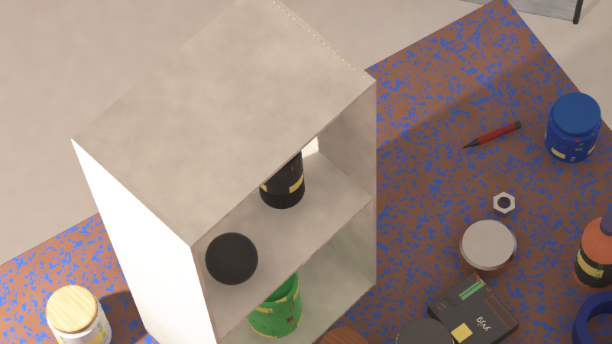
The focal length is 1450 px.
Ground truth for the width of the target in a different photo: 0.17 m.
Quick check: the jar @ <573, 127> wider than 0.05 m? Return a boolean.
True
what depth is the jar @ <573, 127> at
2.17 m
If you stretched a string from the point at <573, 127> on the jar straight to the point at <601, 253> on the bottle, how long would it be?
0.22 m
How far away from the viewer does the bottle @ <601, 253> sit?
2.05 m
